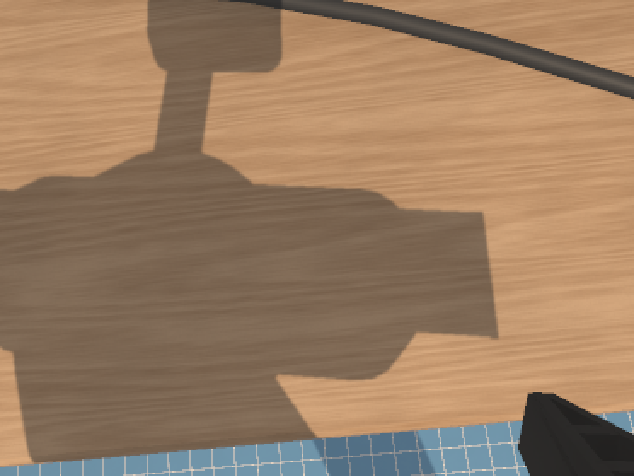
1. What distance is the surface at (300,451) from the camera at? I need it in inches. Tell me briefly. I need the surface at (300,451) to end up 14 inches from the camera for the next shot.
The distance between the lens and the surface at (300,451) is 31 inches.
